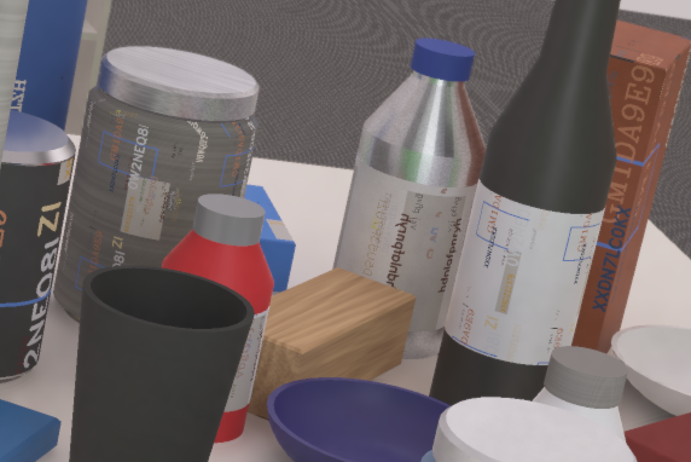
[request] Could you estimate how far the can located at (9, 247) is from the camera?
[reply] 105.4 cm.
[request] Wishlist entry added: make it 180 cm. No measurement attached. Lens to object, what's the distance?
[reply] 105.4 cm.
